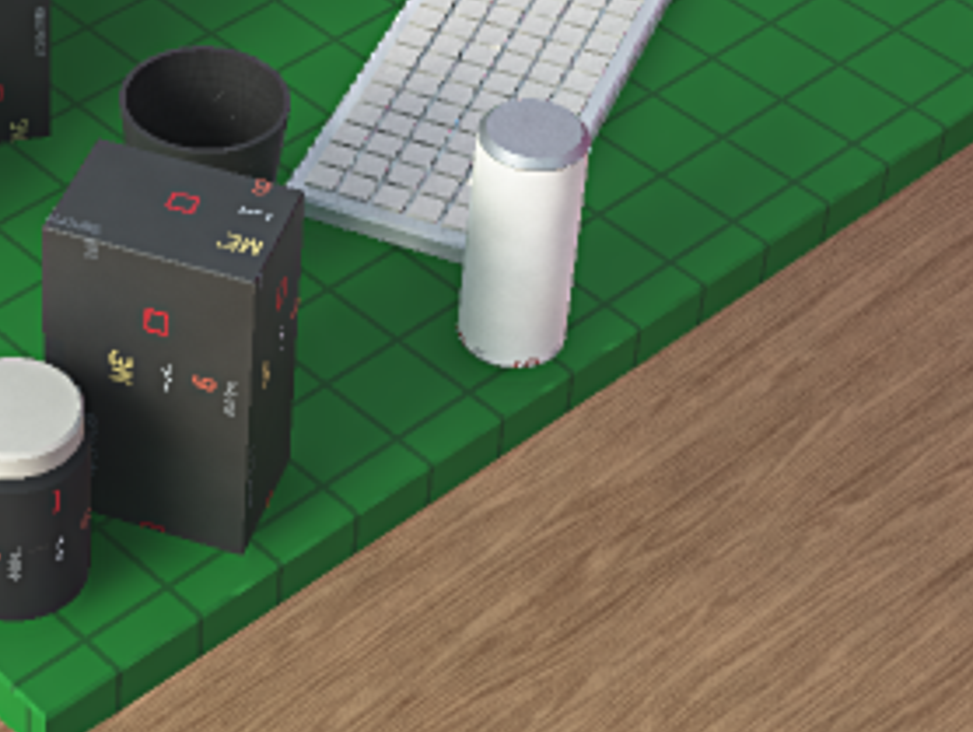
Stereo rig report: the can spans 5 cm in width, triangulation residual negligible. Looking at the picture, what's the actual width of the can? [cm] 5 cm.
